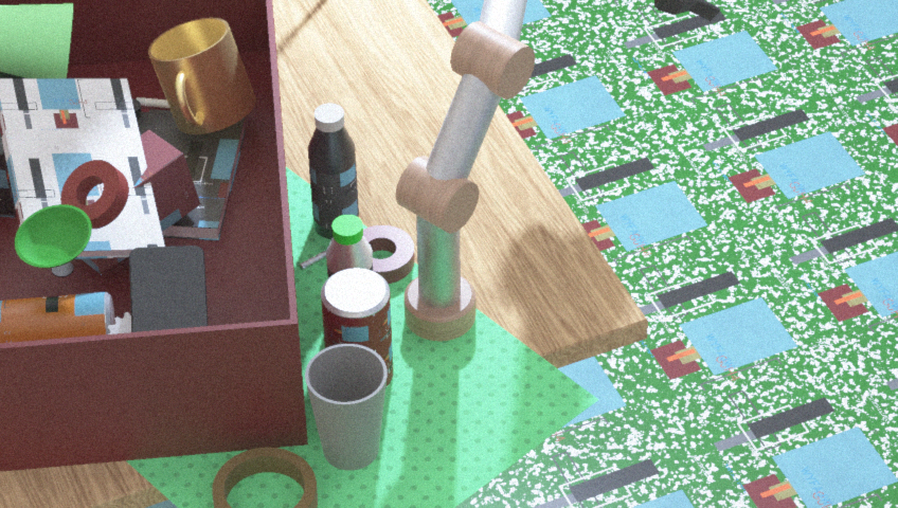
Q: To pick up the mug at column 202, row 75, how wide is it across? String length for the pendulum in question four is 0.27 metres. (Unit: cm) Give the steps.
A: Distance from the camera ≈ 252.8 cm
Edge pixels: (163, 91), (241, 61)
Span in the image = √((241 − 163)² + (91 − 61)²) = 84 px
Focal length ≈ 2370 px
Real span = distance from the camera × span in the image ÷ focal length = 252.8 × 84 ÷ 2370 = 9.0 cm
